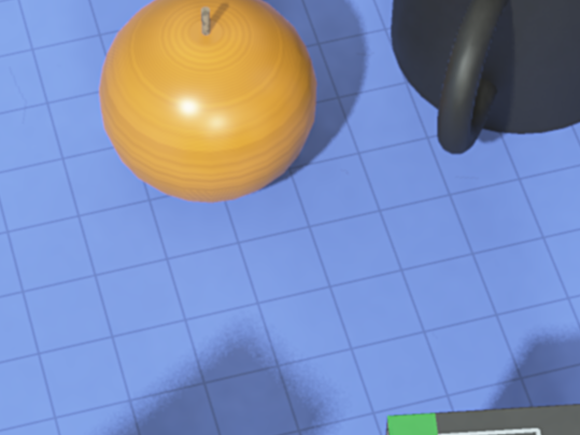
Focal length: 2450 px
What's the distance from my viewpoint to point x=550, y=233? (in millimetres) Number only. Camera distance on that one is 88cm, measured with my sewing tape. 880
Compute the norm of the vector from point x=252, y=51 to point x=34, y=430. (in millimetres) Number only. 149
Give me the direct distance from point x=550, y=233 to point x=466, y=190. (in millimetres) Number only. 34
